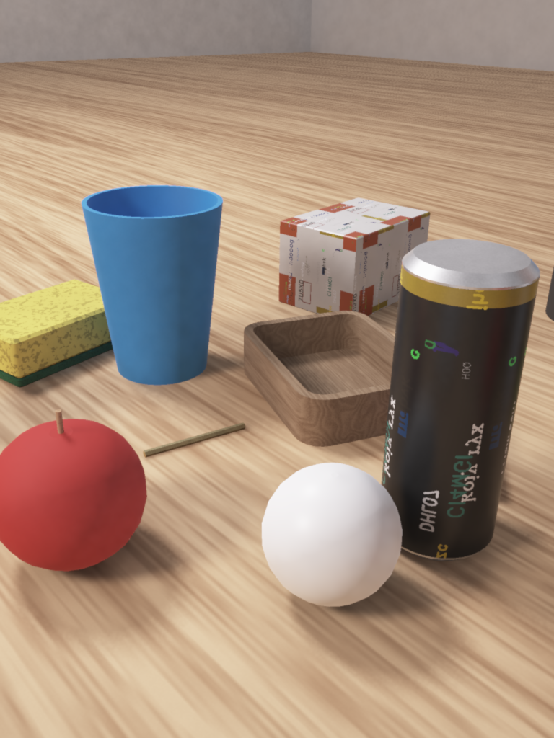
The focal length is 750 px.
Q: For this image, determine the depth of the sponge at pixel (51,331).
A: 479 millimeters
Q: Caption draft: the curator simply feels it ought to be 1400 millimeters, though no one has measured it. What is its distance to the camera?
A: 479 millimeters
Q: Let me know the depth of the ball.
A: 275 millimeters
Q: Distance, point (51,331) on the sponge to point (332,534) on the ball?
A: 275 millimeters
